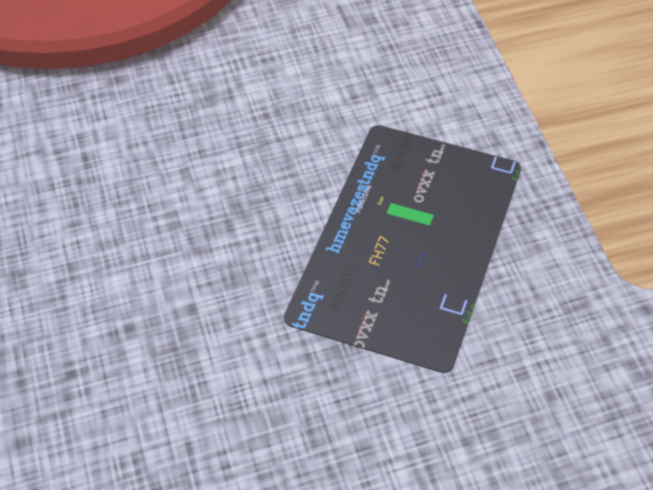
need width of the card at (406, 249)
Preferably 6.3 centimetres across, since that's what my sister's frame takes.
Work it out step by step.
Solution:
Distance from the camera ≈ 36.7 cm
Opposite edges: (328, 218), (485, 272)
Apparent span = √((485 − 328)² + (272 − 218)²) = 166 px
Focal length ≈ 1150 px
Physical span = distance from the camera × apparent span ÷ focal length = 36.7 × 166 ÷ 1150 = 5.3 cm
